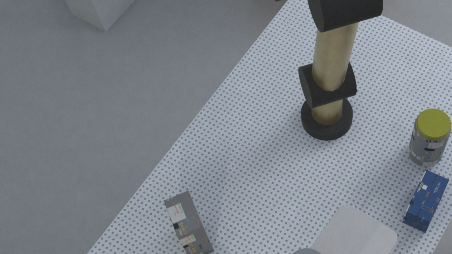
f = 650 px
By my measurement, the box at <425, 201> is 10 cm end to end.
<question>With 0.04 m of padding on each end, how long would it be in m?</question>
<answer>0.18</answer>
